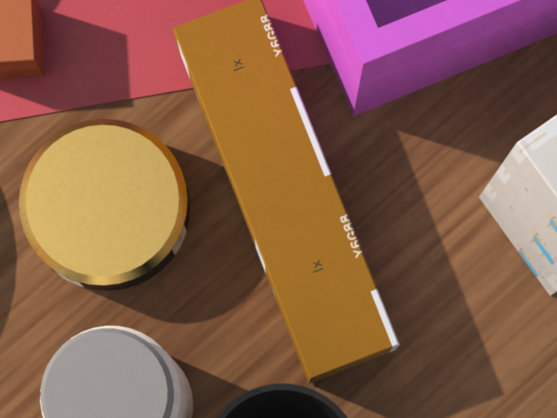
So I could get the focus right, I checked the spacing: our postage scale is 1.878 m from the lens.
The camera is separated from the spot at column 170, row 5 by 0.939 m.
